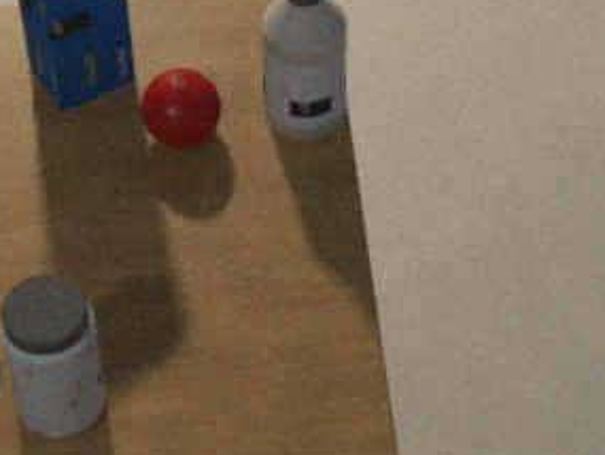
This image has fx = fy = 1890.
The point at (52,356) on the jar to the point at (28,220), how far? The distance is about 0.24 metres.
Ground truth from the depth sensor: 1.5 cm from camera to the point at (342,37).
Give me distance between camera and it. It looks closer to 1.52 metres, so I'd double-check that 1.5 cm.
